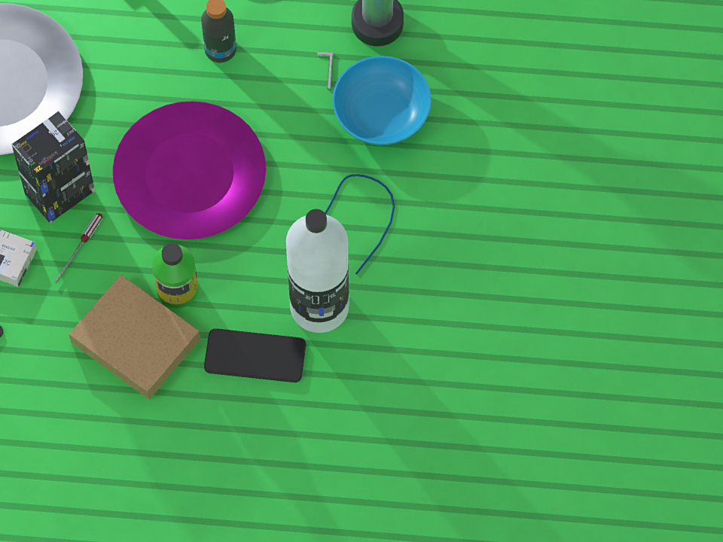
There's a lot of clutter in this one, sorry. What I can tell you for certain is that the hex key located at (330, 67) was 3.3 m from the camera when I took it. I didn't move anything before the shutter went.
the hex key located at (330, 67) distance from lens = 3.3 m
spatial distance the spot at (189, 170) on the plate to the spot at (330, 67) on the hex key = 0.22 m
